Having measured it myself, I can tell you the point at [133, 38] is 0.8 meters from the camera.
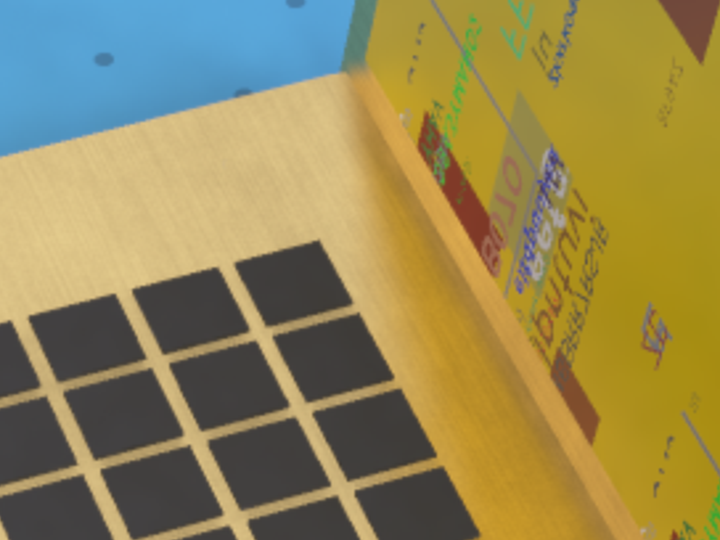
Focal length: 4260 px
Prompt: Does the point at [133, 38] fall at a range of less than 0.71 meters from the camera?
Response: No

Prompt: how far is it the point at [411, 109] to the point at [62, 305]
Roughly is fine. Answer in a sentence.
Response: It comes to 0.07 meters.

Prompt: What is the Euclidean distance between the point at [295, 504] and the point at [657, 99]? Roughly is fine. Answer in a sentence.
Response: I get 0.1 meters.

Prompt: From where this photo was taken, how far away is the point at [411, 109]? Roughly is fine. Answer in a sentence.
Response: The camera is 0.75 meters from the point at [411, 109].

